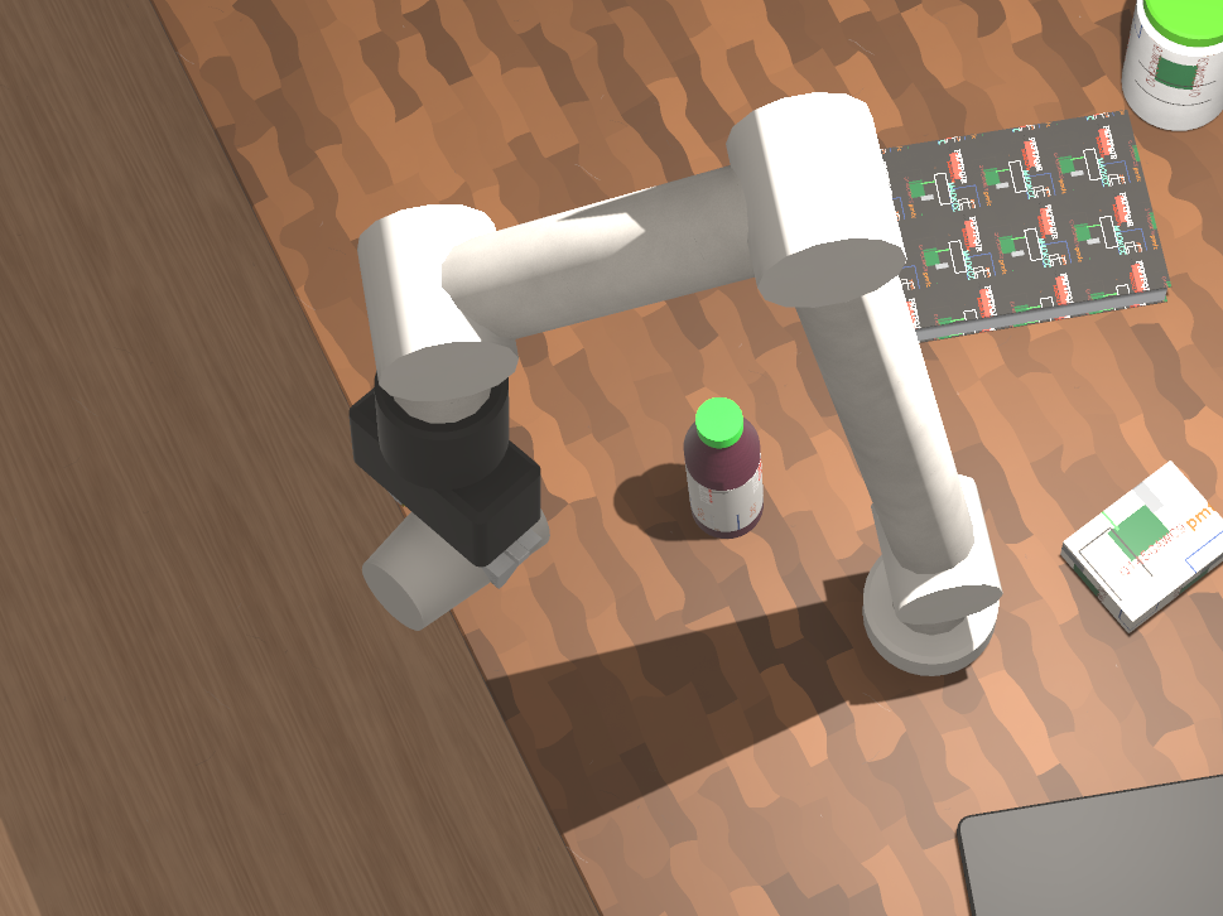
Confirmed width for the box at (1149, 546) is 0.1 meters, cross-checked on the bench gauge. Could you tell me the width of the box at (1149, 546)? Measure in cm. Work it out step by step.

Physical span: about 10.0 cm (as stated)
Answer: 10.0 cm
